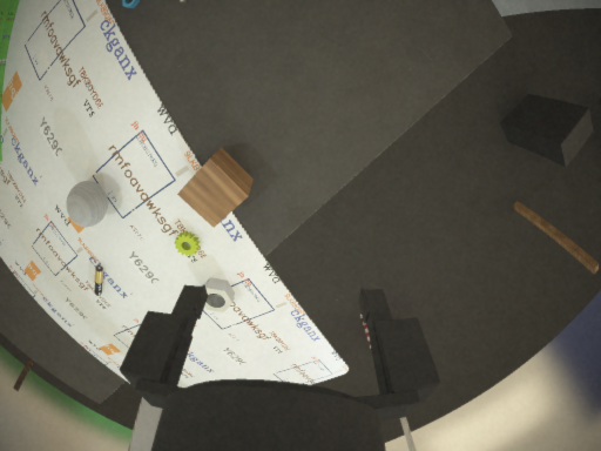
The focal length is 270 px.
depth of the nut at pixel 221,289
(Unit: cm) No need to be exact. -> 26
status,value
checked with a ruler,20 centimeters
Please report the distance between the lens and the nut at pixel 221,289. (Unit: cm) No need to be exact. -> 20
